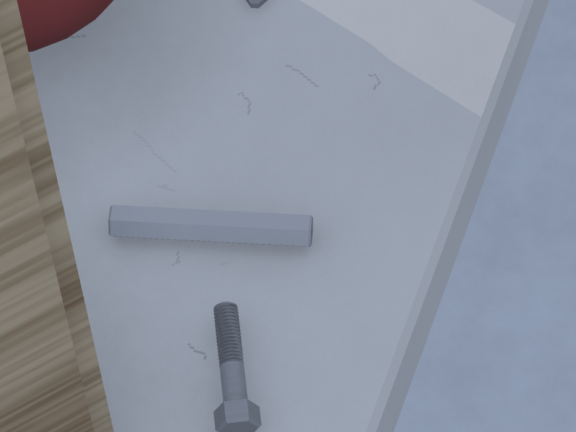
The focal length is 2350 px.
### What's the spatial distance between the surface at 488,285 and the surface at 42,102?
Roughly 42 inches

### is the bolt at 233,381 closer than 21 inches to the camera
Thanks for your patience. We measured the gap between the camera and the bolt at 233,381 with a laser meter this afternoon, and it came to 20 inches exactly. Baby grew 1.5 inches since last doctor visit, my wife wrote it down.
Yes

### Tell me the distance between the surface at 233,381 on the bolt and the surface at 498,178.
Roughly 42 inches

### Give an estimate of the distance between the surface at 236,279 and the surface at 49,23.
Roughly 3 inches

